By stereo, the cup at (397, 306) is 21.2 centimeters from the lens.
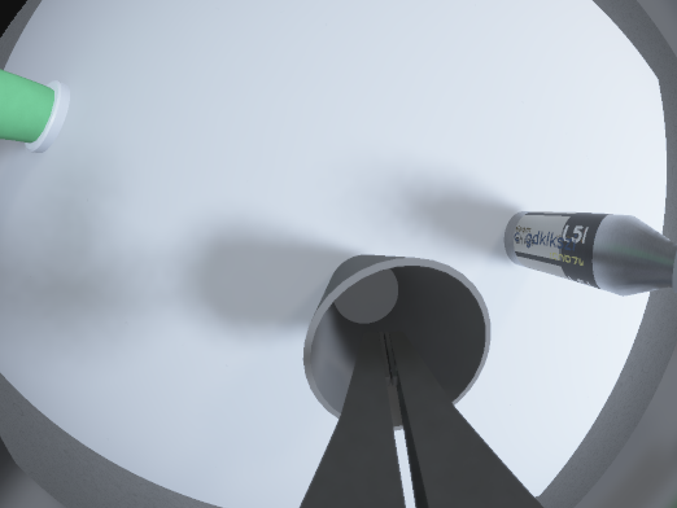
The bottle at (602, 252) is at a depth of 10.9 centimeters.
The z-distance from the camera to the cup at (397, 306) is 21.2 centimeters.
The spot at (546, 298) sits 23.1 centimeters from the camera.
